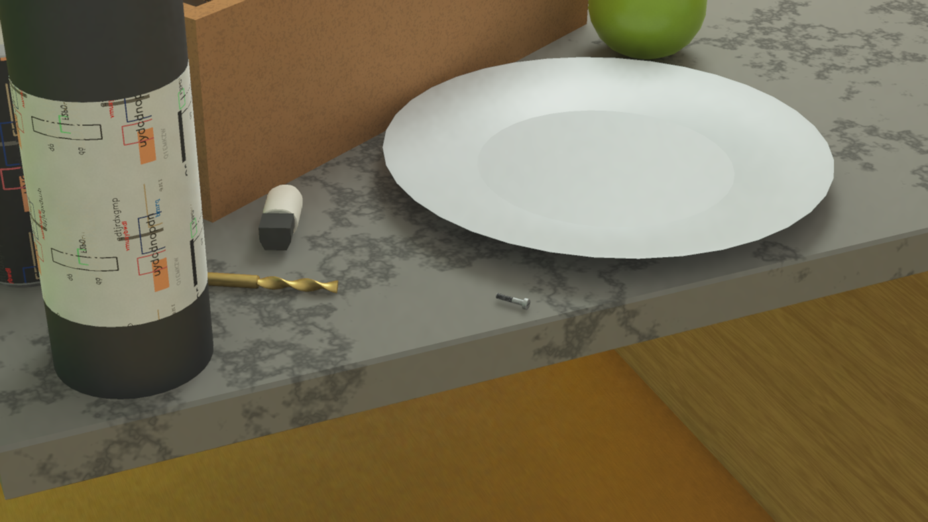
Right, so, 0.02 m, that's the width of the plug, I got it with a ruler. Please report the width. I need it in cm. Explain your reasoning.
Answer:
True span = 2.0 cm (as stated)
So the width is 2.0 cm.
